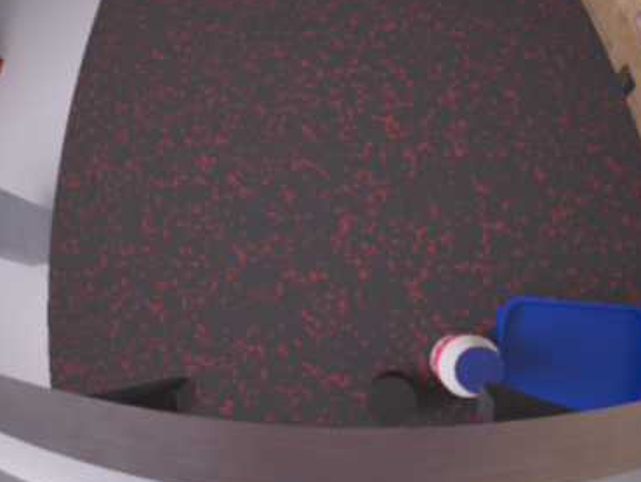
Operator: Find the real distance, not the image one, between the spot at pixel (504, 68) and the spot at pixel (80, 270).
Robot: 521 mm
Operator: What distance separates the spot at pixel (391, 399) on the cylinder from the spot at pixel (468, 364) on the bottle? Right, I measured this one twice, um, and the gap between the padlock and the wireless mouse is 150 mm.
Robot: 76 mm
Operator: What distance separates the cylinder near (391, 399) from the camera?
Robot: 286 mm
